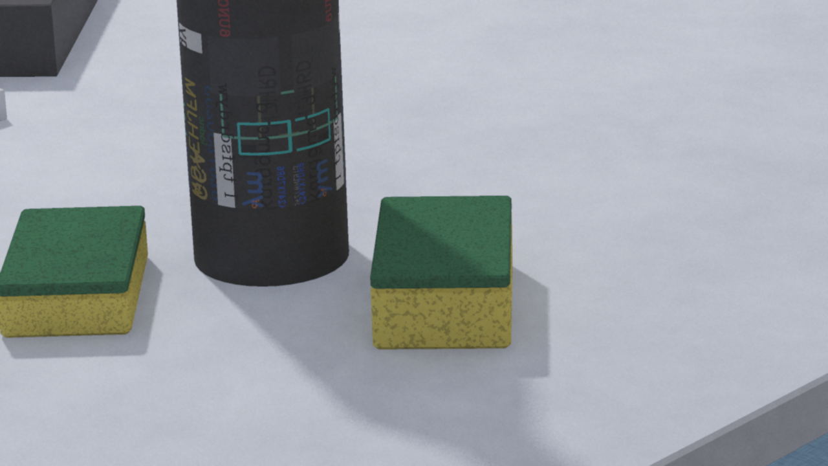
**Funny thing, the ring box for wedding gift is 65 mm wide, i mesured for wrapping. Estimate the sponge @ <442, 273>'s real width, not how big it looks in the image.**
Around 63 mm across.

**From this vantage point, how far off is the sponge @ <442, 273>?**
Its depth is about 1174 mm.

